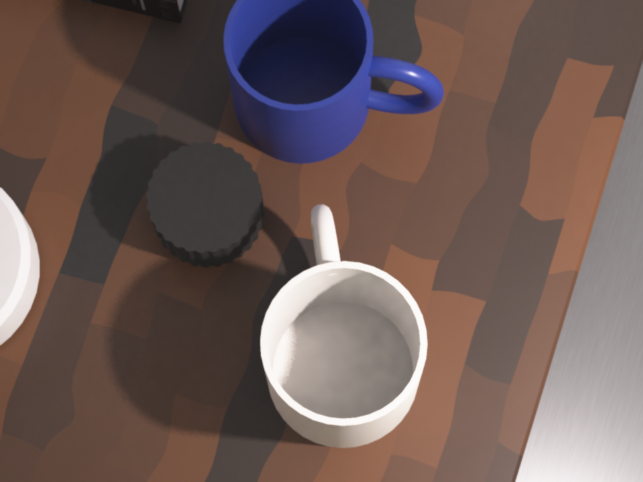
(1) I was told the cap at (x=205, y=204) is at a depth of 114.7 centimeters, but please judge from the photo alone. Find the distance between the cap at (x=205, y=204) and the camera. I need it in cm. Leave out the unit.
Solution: 84.9
